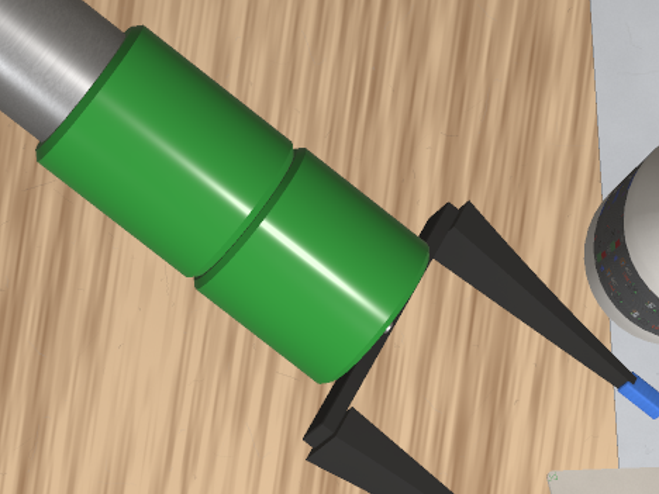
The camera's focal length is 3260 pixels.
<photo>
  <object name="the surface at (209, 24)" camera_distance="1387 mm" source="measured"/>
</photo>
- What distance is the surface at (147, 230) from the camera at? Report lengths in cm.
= 119.1
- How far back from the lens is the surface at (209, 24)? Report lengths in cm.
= 138.7
